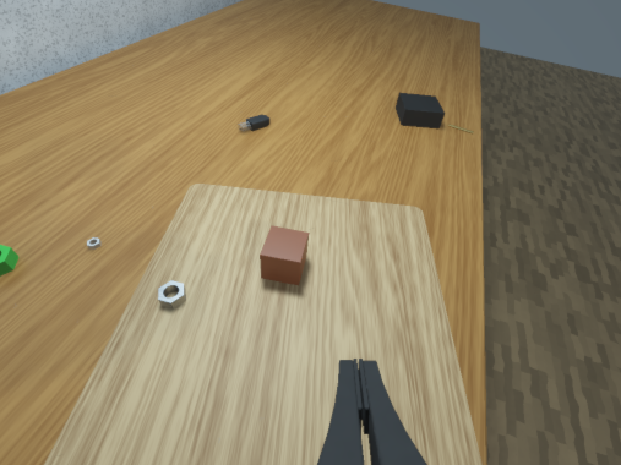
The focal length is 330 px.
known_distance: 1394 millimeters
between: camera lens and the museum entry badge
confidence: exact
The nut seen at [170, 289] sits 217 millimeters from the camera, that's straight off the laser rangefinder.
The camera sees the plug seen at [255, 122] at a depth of 347 millimeters.
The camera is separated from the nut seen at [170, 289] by 217 millimeters.
